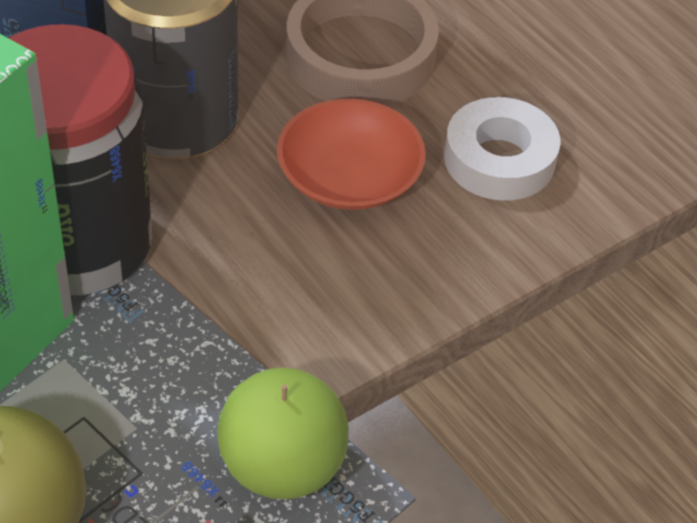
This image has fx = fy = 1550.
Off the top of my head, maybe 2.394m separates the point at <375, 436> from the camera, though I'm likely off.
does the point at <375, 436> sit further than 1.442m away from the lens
Yes
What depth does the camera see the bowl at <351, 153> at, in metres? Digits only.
0.908
